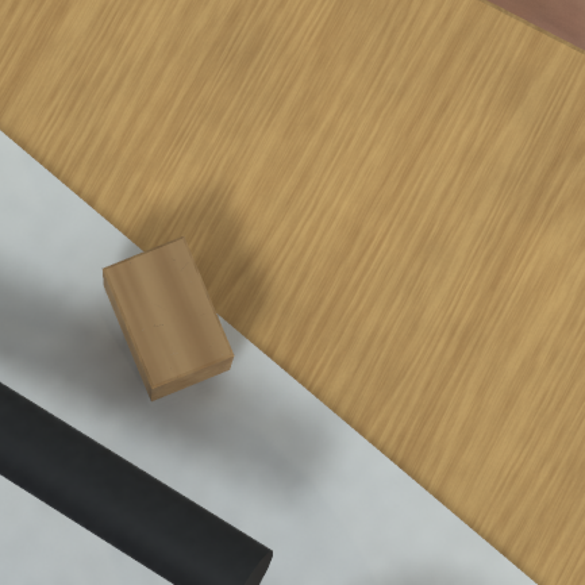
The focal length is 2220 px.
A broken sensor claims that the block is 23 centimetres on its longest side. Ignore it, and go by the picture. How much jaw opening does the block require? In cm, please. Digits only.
2.7
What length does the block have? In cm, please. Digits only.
4.2
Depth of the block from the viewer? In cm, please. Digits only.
64.2
